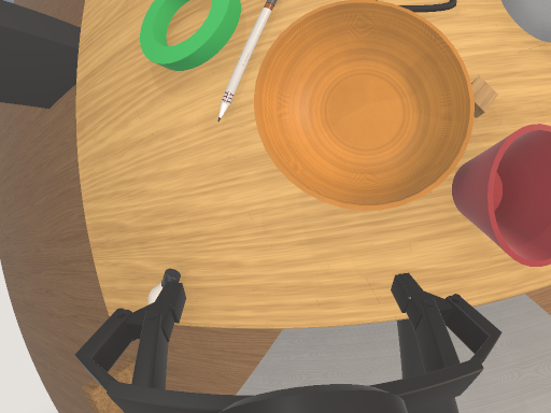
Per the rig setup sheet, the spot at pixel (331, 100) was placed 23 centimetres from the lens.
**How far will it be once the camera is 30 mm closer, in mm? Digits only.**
200

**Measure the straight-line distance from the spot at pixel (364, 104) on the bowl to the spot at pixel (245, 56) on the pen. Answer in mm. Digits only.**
124

